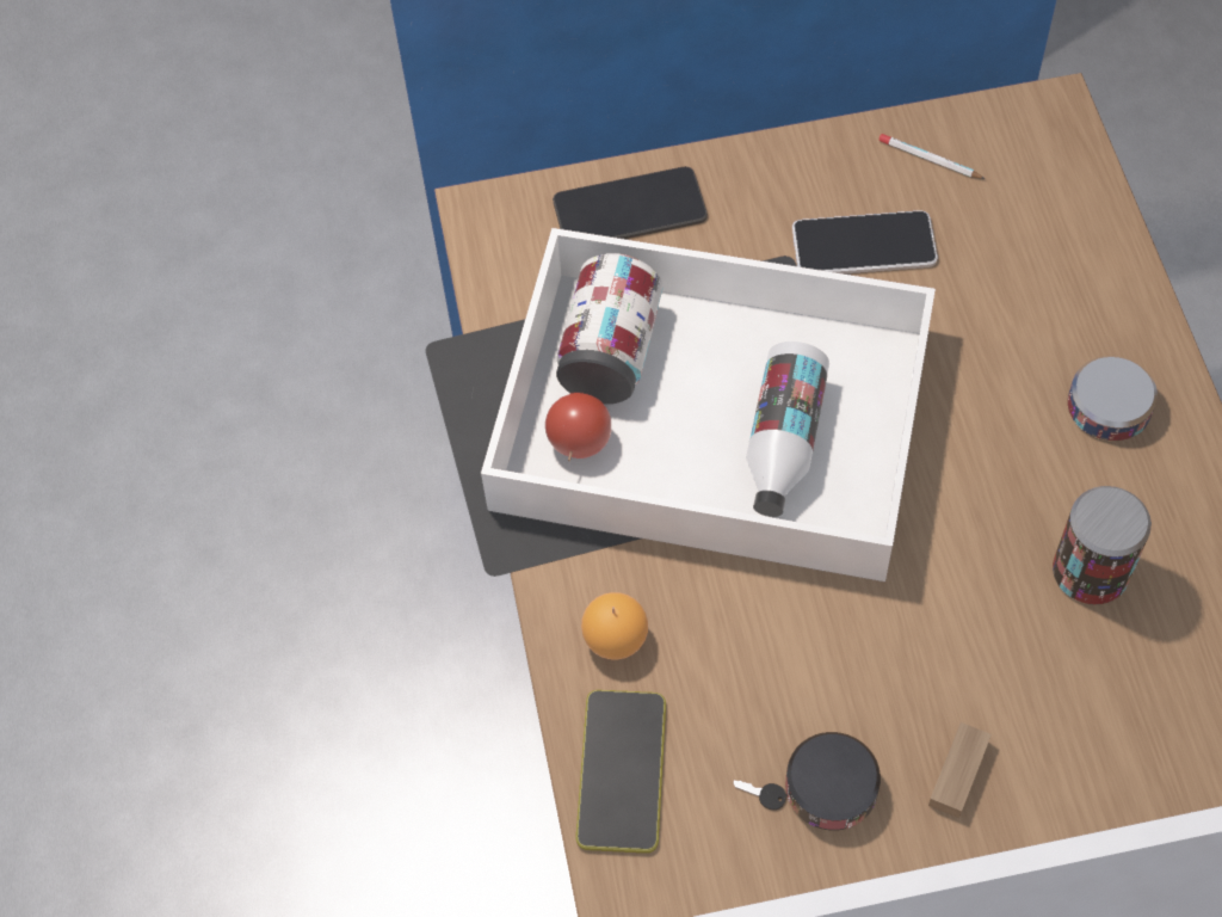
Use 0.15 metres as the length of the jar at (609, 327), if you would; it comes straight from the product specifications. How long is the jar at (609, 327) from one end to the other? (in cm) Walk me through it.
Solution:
True size ≈ 15.0 cm (your figure)
Answer: 15.0 cm
